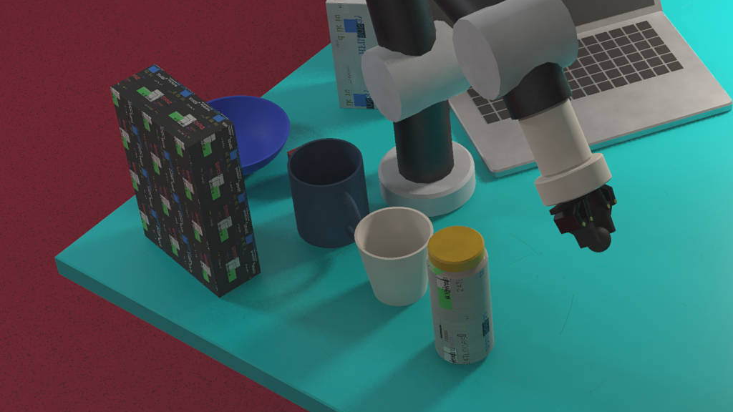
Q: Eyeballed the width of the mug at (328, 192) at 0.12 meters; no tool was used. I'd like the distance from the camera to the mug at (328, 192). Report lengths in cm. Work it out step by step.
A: True span ≈ 8.5 cm
Endpoints: (292, 199), (366, 187)
Span in pixels = √((366 − 292)² + (199 − 187)²) = 75 px
Focal length ≈ 1950 px
Depth = focal length × true span ÷ span in pixels = 1950 × 8.5 ÷ 75 = 221.0 cm
